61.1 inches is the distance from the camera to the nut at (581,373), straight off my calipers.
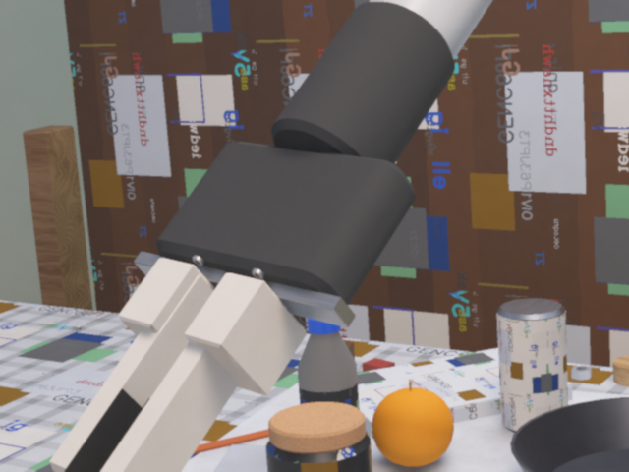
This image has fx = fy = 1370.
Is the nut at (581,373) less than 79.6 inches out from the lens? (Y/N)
Y

